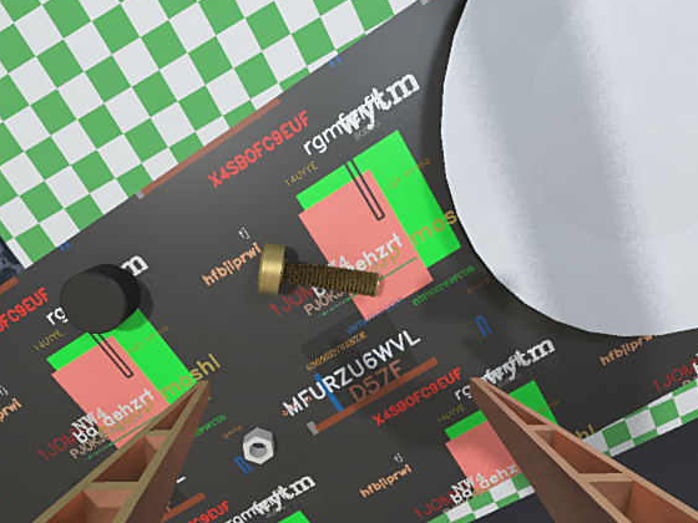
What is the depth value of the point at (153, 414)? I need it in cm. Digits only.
26.7

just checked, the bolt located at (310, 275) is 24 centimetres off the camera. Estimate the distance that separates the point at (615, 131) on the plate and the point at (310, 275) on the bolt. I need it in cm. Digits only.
20

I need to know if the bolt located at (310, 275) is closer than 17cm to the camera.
No.

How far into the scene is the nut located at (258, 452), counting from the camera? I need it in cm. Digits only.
27.7

